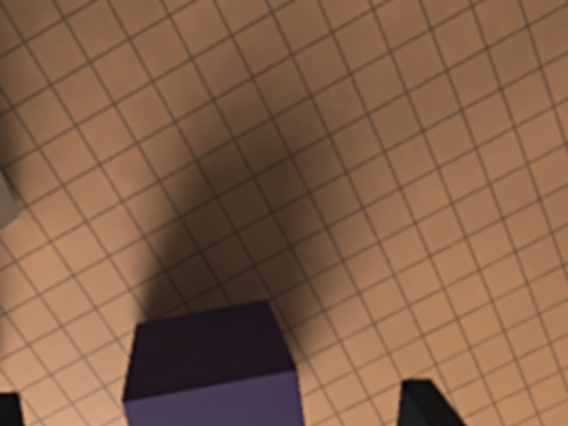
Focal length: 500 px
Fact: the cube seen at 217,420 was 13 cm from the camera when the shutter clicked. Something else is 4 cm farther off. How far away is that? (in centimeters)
17
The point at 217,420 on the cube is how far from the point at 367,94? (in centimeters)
10.9
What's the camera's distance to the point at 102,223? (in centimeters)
15.8
